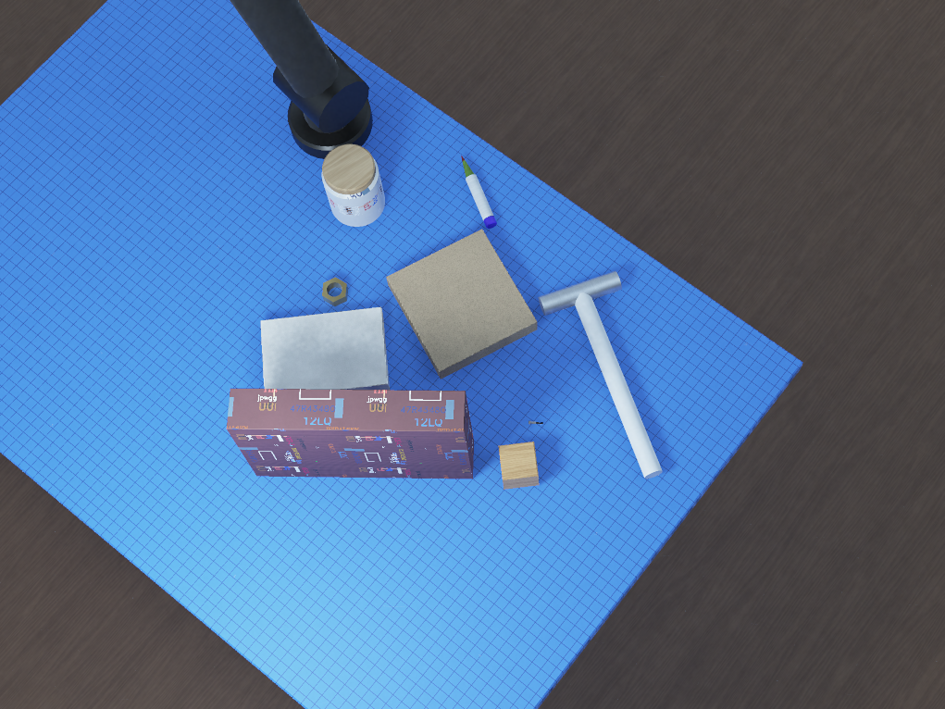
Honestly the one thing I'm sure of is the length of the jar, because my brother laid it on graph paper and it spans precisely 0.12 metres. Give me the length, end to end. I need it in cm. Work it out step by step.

Real size ≈ 12.0 cm (your figure)
No estimate is needed, so the answer is 12.0 cm.
